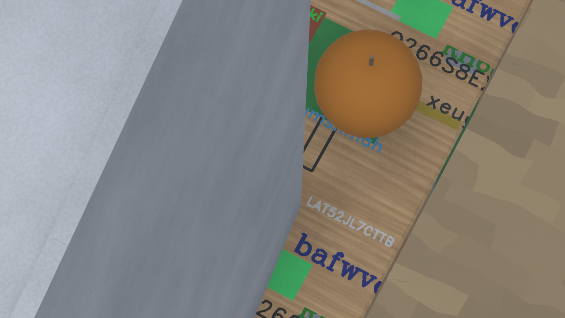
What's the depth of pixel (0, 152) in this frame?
358 millimeters
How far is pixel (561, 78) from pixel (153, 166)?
1214 millimeters
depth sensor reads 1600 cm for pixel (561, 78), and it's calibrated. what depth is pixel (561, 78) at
1600 cm can't be right. It looks like about 1574 millimeters.
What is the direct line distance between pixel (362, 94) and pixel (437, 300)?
718 millimeters
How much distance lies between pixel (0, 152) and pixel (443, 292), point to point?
1169 millimeters
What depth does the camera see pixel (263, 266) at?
771 millimeters
